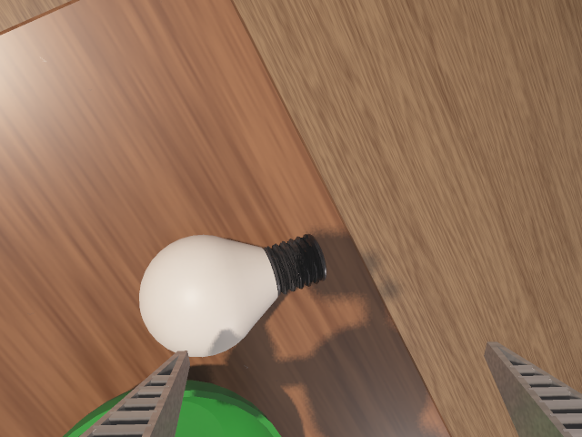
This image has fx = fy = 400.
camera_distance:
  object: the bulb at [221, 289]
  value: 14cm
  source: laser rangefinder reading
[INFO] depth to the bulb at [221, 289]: 14cm
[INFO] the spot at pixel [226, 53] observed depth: 17.2cm
